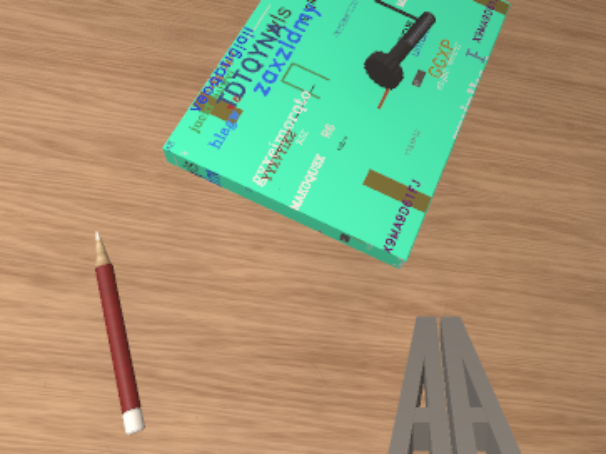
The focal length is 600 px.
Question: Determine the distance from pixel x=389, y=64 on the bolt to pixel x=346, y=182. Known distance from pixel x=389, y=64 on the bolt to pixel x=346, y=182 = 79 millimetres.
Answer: Going straight from pixel x=389, y=64 on the bolt to pixel x=346, y=182 covers 79 millimetres.

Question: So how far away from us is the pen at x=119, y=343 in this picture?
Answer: The z-distance from the camera to the pen at x=119, y=343 is 347 millimetres.

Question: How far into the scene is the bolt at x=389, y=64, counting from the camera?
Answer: Relative to the camera, the bolt at x=389, y=64 sits at a depth of 363 millimetres.

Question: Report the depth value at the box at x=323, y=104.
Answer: The box at x=323, y=104 has a depth from the camera of 380 millimetres.

